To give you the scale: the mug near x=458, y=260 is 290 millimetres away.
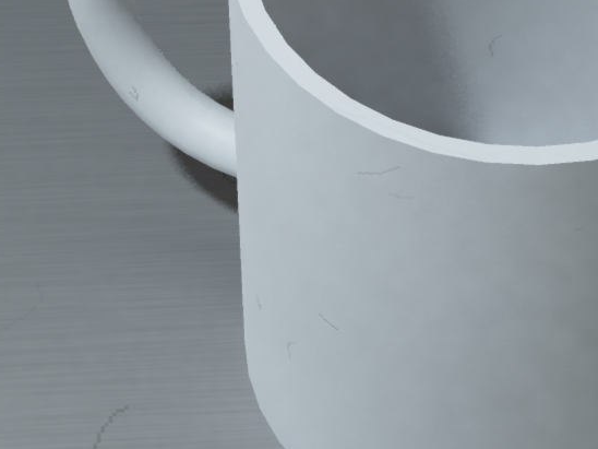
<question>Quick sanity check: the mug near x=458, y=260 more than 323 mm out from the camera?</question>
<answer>no</answer>
